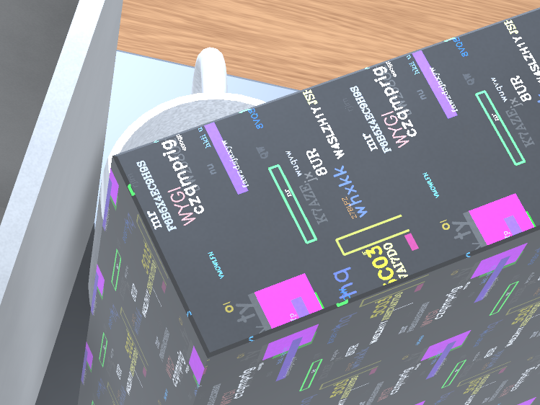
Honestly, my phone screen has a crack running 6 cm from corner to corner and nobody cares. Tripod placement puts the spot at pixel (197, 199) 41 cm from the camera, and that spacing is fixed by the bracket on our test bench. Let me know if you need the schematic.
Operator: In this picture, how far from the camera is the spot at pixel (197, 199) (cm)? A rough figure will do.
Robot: 41 cm.
